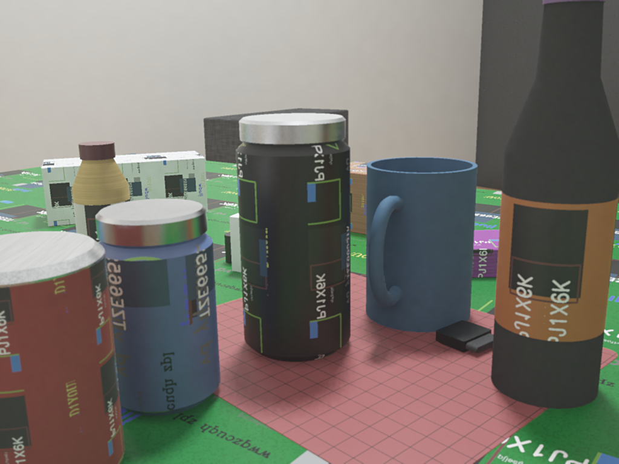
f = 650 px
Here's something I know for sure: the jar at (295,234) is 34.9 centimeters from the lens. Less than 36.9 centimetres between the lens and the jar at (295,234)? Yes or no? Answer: yes
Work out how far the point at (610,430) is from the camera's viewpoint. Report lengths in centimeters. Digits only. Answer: 30
